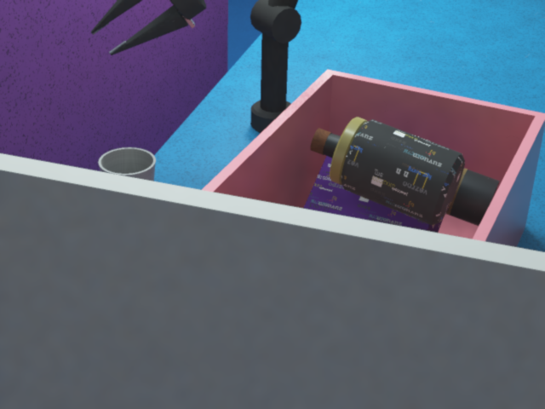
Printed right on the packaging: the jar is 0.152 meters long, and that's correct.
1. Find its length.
0.152 meters
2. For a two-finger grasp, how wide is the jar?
Approx. 0.091 meters
